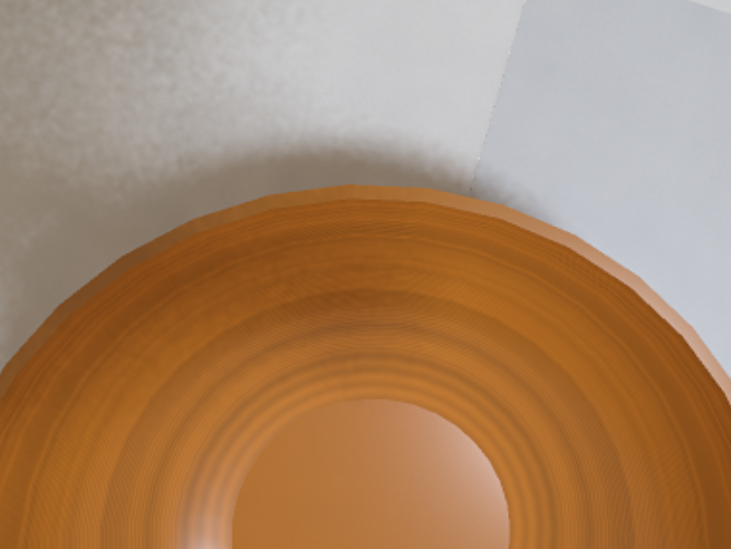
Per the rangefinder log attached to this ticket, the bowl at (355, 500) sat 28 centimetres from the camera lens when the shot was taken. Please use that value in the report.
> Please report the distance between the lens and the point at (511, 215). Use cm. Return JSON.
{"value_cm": 21.4}
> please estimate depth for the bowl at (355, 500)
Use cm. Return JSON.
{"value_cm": 28}
